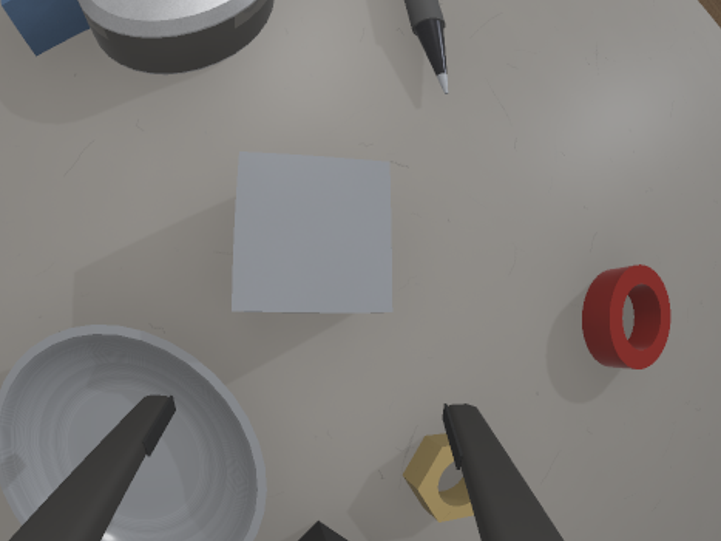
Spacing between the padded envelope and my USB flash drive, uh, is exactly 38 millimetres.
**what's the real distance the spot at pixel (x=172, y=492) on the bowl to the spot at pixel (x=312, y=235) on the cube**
109 millimetres.

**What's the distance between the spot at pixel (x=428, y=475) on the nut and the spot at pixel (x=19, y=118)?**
218 millimetres.

